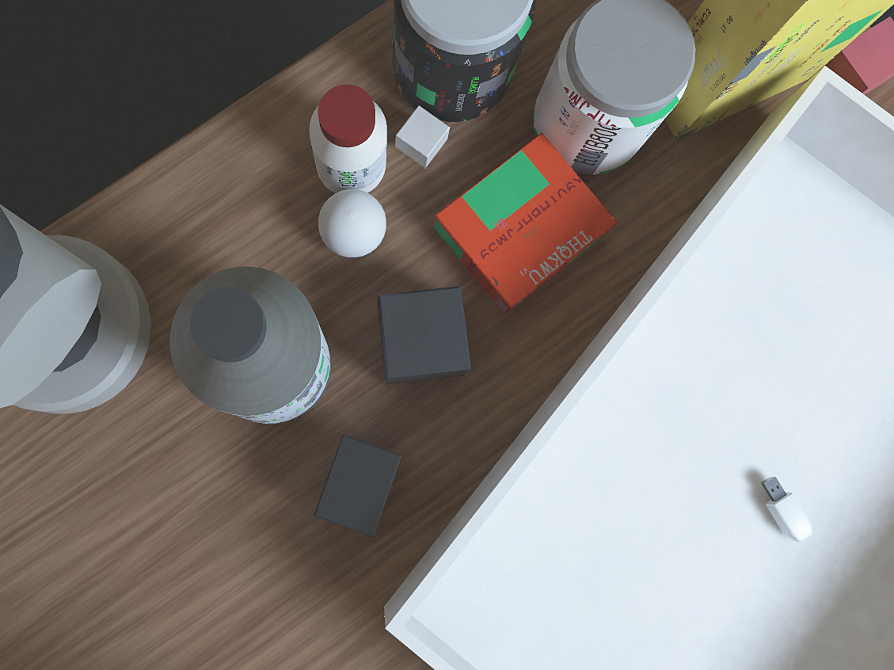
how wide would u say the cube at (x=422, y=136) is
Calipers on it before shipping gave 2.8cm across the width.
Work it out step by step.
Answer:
Actual size ~ 2.8 cm (as stated)
Answer: 2.8 cm
